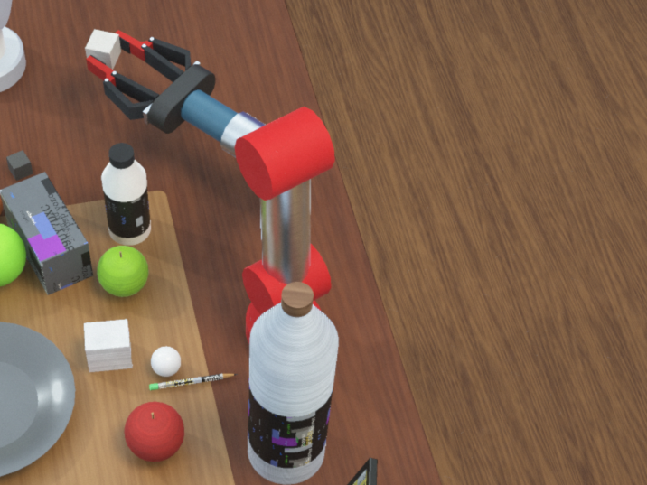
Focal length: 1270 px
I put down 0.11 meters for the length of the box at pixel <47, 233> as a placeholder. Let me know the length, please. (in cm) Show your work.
Depth ≈ 157.9 cm
Edge pixels: (19, 183), (75, 283)
Apparent size = sqrt((75 - 19)^2 + (283 - 183)^2) = 115 px
Real size = depth * apparent size / focal length = 157.9 * 115 / 1270 = 14.3 cm
